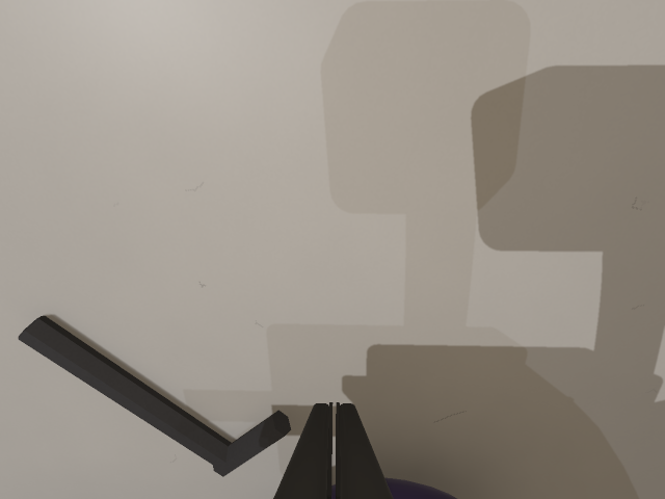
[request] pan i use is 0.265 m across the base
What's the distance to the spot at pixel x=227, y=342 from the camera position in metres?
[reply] 0.106
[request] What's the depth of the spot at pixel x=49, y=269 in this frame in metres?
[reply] 0.098
